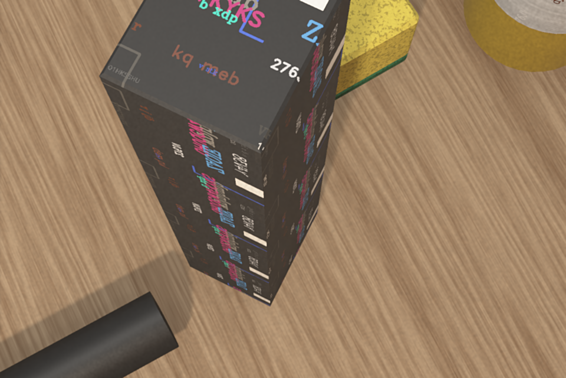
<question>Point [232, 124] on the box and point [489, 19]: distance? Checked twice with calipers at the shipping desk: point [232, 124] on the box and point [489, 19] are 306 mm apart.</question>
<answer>306 mm</answer>
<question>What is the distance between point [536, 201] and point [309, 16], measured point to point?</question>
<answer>304 mm</answer>
